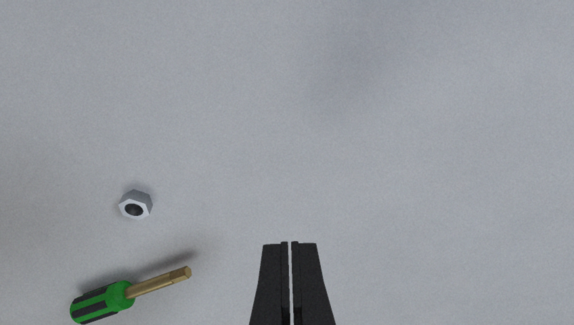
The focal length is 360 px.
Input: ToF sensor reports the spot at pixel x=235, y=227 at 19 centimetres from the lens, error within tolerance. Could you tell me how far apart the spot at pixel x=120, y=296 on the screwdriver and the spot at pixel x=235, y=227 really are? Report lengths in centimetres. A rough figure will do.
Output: 8 centimetres
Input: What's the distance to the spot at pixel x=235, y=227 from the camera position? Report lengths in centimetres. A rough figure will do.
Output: 19 centimetres
